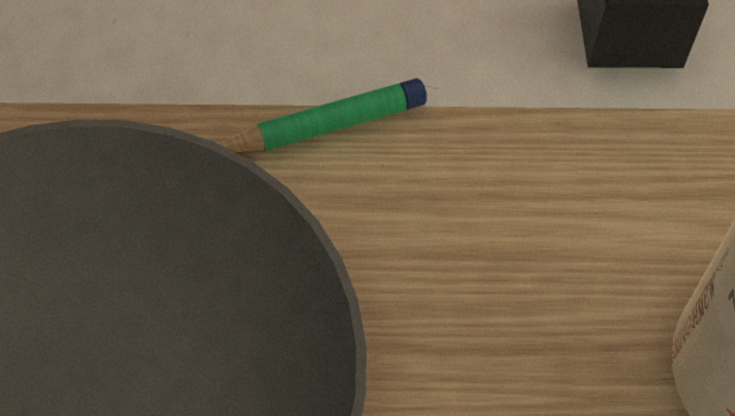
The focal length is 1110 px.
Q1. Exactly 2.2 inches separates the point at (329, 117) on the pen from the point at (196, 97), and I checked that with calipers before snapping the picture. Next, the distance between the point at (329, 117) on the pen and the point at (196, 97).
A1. 2.2 inches

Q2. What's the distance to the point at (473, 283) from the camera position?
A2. 15.2 inches

